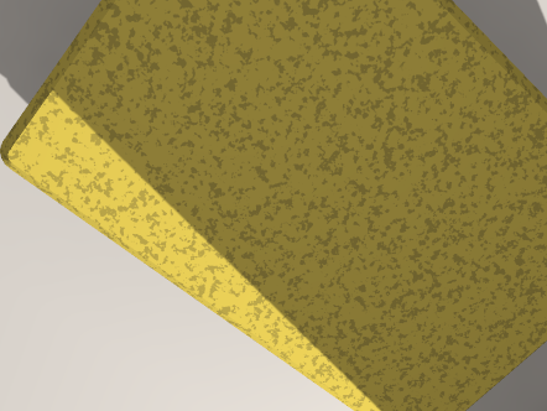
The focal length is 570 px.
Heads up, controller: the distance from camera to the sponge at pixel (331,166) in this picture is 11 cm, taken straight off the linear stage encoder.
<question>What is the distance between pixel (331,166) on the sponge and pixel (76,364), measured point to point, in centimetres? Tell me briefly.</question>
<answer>10 cm</answer>
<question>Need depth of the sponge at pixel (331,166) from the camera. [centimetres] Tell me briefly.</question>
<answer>11 cm.</answer>
